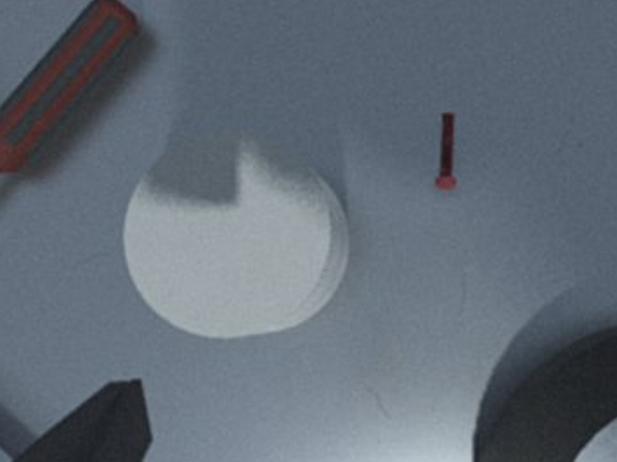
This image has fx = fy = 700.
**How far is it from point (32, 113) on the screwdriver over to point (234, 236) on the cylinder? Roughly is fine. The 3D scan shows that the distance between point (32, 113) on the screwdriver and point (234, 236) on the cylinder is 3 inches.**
Straight line: 3 inches.

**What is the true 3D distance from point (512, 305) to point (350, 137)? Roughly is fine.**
It comes to 3 inches.

